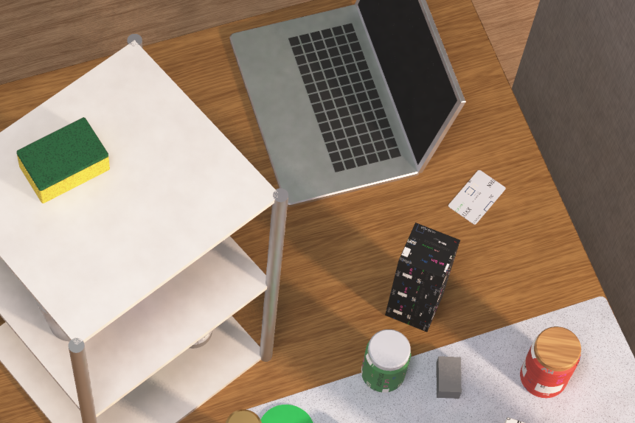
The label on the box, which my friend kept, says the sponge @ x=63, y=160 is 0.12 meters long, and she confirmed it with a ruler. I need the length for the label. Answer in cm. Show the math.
Real span = 12.0 cm (as stated)
So the length is 12.0 cm.
